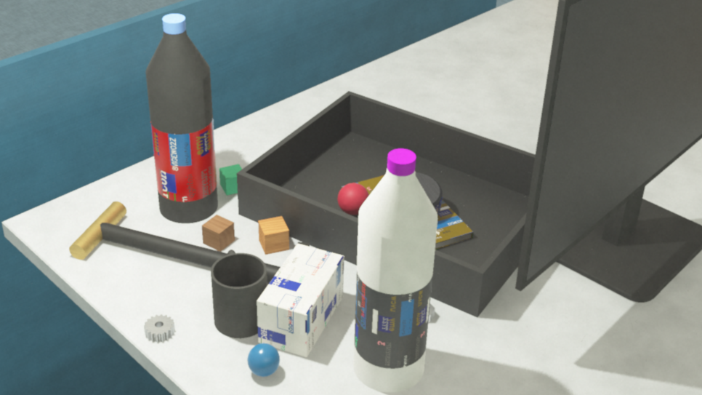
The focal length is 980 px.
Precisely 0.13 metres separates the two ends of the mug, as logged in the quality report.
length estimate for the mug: 0.13 metres
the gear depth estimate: 1.5 metres
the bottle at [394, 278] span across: 0.1 metres
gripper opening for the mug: 0.07 metres
